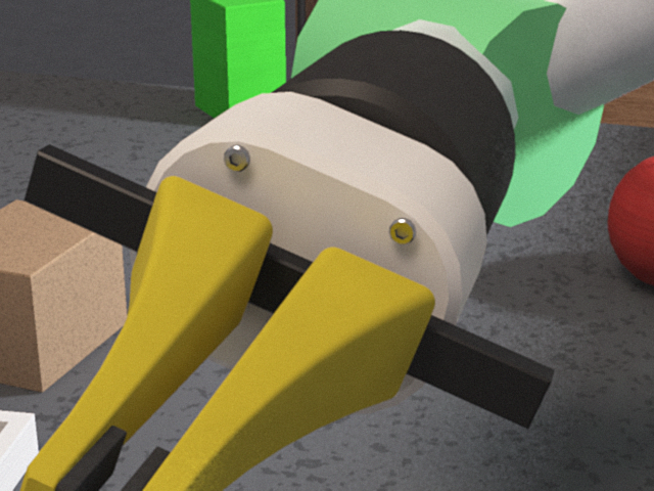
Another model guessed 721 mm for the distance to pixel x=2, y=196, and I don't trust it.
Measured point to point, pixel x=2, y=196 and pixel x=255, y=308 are 594 mm apart.
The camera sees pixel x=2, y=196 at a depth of 817 mm.
